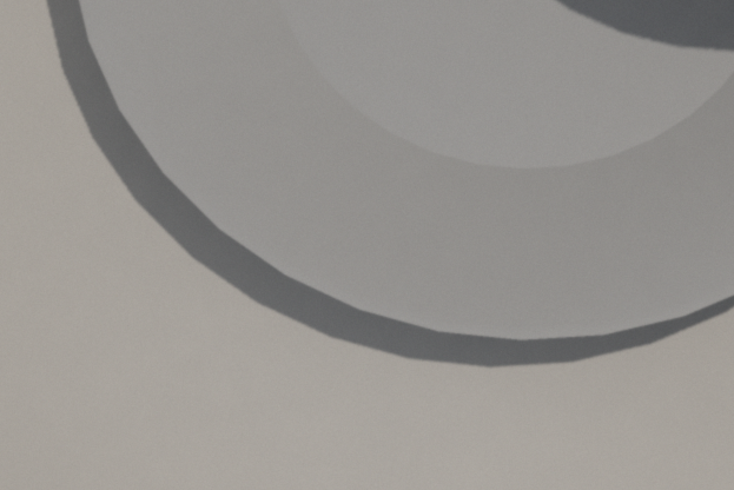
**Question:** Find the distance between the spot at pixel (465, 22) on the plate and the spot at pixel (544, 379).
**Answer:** 8 cm

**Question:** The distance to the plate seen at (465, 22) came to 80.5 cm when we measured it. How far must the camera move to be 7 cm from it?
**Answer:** 73.5 cm

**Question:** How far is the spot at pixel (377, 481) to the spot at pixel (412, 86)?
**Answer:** 7.8 cm

